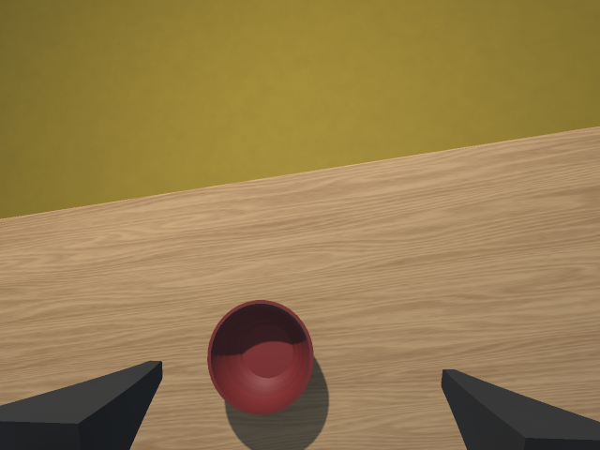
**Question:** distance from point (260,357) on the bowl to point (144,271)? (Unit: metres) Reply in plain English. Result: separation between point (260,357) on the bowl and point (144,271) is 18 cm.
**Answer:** It's 0.18 m.

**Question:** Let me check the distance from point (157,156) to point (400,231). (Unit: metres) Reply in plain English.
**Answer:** I get 1.653 m.

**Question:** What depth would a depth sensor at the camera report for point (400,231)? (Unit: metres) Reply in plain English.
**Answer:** The camera is 0.413 m from point (400,231).

